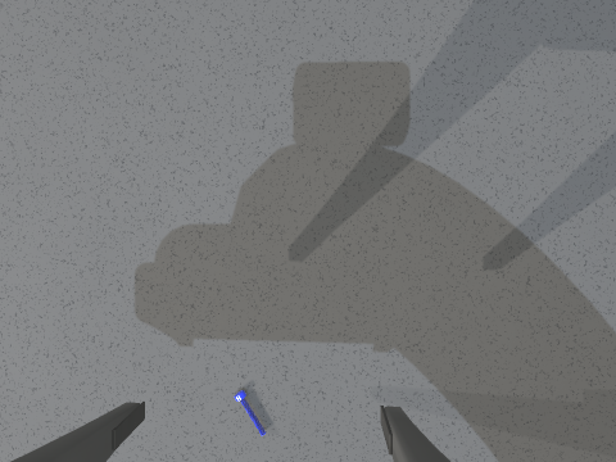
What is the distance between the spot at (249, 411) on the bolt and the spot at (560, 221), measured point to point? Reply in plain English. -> 7.1in or so.
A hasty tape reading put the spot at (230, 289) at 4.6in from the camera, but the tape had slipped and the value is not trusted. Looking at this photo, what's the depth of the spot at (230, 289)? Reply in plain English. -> 8.1in.
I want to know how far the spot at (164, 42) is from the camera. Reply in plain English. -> It's roughly 8.2in from the lens.
